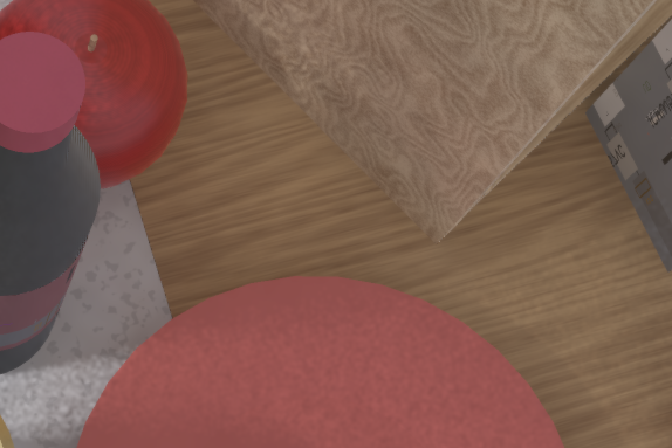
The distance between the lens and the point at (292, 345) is 86.8 centimeters.
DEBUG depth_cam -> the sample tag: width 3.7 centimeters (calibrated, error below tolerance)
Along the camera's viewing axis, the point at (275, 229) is 89.3 centimeters out.
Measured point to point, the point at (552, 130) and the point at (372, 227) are 8.1 centimeters apart.
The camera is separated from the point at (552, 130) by 91.7 centimeters.
